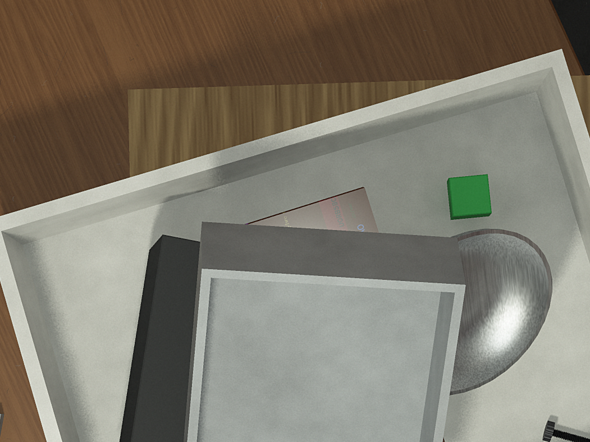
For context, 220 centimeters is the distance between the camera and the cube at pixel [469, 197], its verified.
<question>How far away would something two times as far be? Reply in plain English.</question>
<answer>That would be 440 centimeters.</answer>
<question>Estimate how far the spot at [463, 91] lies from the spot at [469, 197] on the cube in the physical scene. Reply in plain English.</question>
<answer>14 centimeters</answer>
